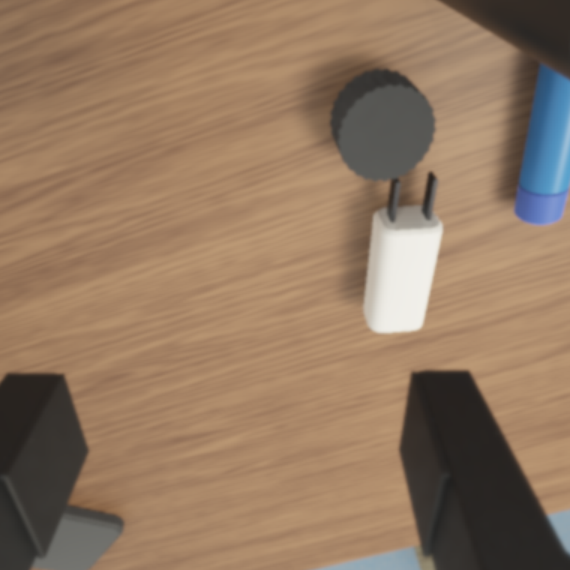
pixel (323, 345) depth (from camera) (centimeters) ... 23.1
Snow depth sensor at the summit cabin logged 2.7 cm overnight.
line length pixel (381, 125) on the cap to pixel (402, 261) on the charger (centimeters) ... 5
